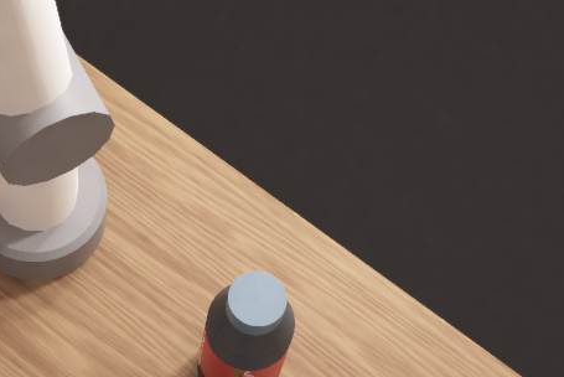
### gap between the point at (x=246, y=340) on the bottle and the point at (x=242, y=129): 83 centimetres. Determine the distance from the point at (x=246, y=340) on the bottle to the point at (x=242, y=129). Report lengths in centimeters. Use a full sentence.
The straight-line distance between the point at (x=246, y=340) on the bottle and the point at (x=242, y=129) is 83 centimetres.

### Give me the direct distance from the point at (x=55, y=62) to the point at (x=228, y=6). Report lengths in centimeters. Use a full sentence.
In the real scene, the point at (x=55, y=62) and the point at (x=228, y=6) are separated by 94.4 centimetres, point to point.

